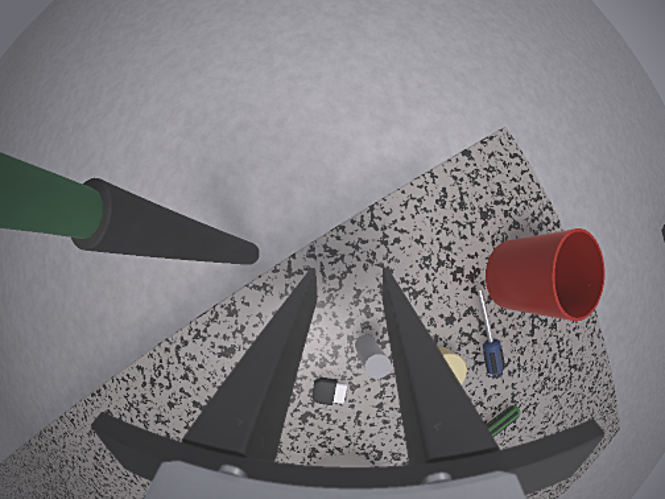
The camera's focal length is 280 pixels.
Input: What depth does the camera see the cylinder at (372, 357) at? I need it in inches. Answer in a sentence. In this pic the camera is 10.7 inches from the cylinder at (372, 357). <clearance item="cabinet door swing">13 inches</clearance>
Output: Along the camera's viewing axis, the cylinder at (372, 357) is 10.7 inches out.
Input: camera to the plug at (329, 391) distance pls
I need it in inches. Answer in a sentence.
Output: The depth of the plug at (329, 391) is 13.4 inches.
